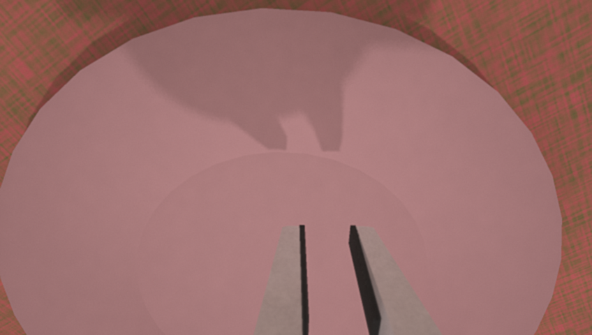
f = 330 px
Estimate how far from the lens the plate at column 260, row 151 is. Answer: 0.127 m
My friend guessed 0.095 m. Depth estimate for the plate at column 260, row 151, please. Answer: 0.127 m
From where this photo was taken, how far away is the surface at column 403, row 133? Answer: 0.118 m
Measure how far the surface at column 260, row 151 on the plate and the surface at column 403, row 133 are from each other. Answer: 0.053 m
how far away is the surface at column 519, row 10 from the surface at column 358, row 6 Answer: 0.055 m
